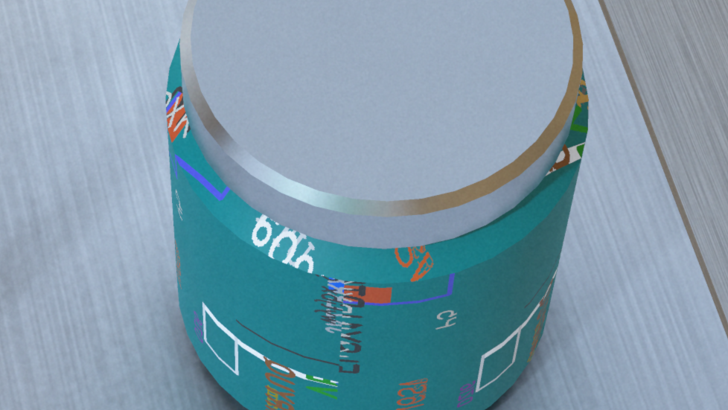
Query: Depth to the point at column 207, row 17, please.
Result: The camera is 426mm from the point at column 207, row 17.
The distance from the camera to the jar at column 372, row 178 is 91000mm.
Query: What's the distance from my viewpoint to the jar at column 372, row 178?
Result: 91000mm can't be right. It looks like about 410mm.
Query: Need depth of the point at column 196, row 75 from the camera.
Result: Depth: 419mm.
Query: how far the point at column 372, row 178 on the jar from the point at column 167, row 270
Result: ~108mm
